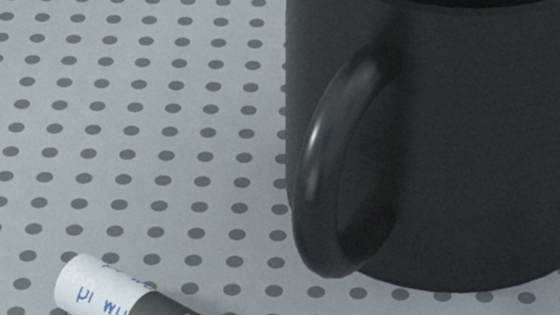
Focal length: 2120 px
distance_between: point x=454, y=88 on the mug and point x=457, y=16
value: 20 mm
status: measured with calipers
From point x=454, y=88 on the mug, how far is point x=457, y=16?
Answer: 20 mm
